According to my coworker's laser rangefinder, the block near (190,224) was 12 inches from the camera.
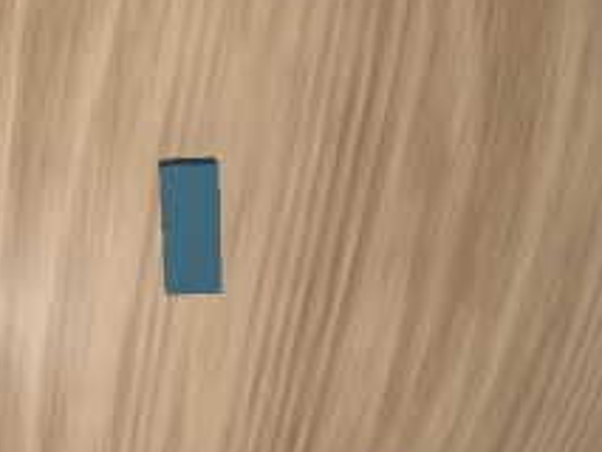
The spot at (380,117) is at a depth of 13.4 inches.
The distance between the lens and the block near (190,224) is 12 inches.
